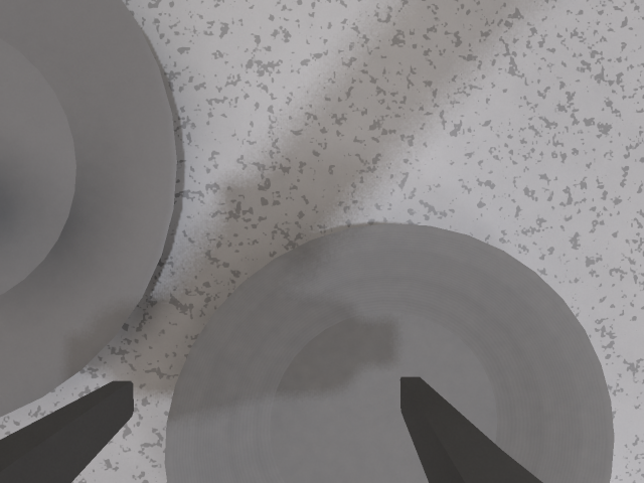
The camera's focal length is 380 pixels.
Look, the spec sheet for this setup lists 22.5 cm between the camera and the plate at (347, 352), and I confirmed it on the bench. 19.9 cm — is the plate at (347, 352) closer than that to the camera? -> no
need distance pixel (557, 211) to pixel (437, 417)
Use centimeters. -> about 17 cm
